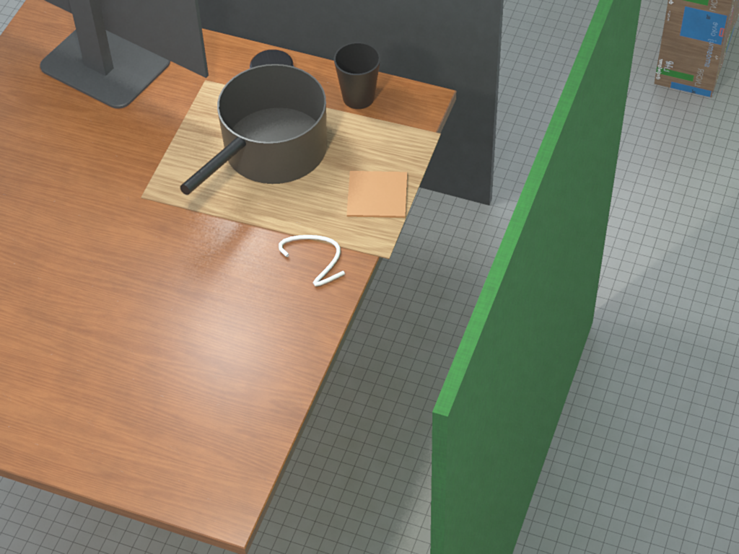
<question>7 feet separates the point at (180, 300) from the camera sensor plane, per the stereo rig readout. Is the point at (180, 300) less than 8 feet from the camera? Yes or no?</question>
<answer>yes</answer>
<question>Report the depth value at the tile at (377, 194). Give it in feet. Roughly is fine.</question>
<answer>about 7 feet</answer>
